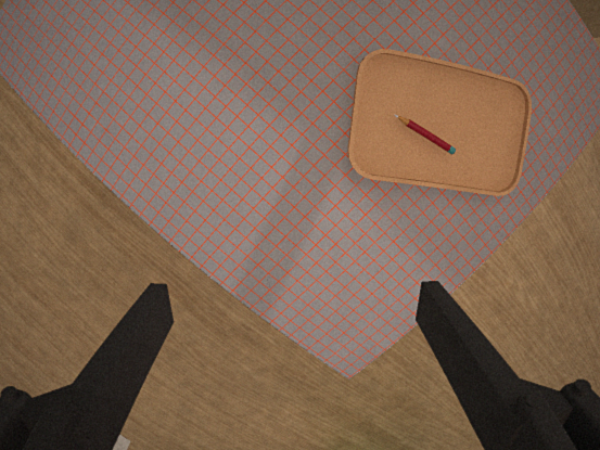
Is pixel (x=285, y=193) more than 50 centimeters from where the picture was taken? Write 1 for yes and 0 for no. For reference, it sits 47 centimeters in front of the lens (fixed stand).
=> 0
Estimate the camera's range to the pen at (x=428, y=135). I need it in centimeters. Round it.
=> 43 centimeters from the camera.
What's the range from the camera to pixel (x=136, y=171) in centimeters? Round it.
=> Depth: 46 centimeters.
